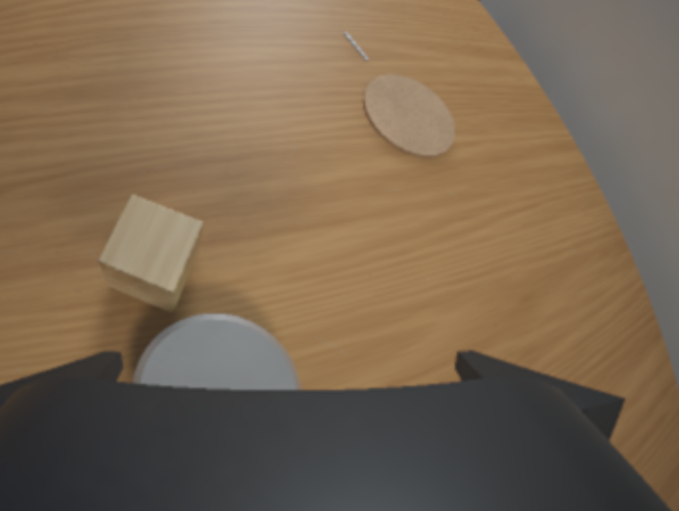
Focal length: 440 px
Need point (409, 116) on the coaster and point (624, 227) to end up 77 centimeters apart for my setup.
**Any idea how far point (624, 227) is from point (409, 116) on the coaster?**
I'd say 33.7 centimeters.

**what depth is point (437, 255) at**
About 32.3 centimeters from the camera.

